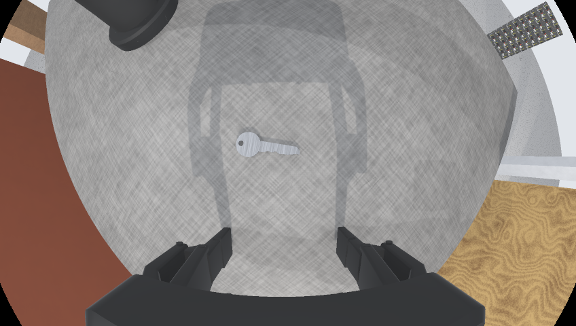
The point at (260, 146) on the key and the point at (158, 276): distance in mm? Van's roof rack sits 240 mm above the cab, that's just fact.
~106 mm
